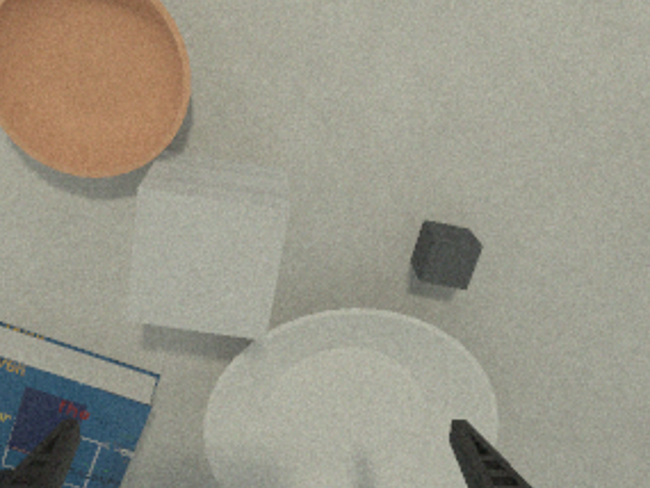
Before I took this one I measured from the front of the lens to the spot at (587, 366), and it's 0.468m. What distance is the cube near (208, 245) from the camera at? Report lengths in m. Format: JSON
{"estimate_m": 0.325}
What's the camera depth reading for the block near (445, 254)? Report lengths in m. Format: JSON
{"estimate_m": 0.39}
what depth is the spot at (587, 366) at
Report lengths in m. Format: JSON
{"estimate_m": 0.468}
